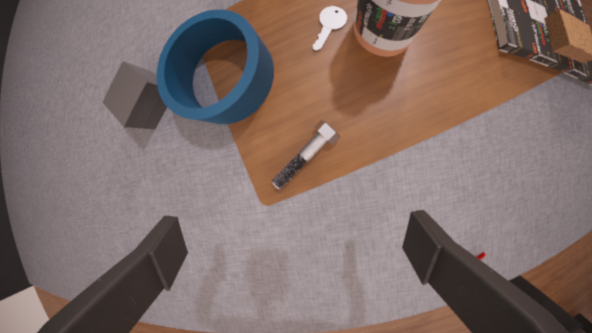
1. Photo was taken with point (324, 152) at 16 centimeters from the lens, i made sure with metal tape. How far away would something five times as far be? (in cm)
80 centimeters
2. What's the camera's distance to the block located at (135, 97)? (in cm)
14 centimeters
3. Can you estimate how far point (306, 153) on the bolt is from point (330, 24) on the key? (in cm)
9 centimeters
